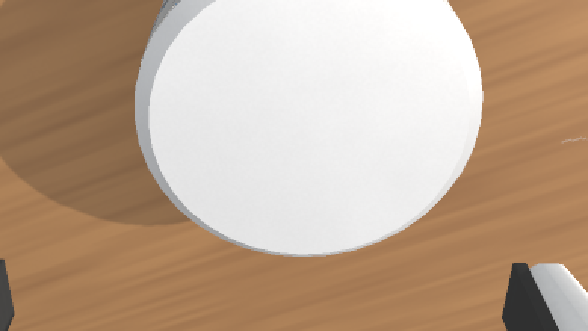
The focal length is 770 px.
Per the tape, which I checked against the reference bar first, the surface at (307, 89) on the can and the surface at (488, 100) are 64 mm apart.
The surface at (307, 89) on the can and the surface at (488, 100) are 64 mm apart.
